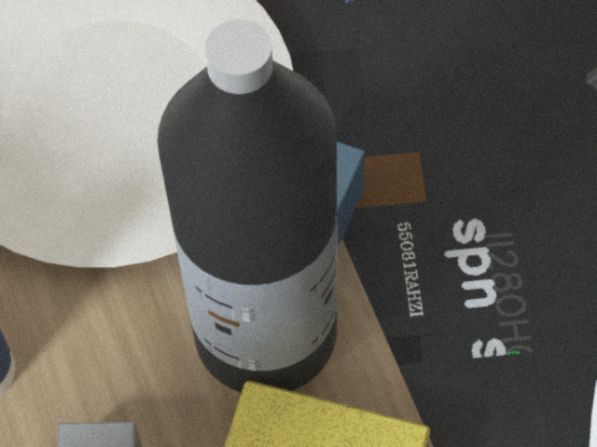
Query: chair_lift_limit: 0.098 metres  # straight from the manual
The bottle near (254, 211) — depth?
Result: 0.79 metres.
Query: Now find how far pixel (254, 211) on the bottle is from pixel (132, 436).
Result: 0.21 metres.
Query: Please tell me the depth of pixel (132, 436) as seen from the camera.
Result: 0.94 metres.
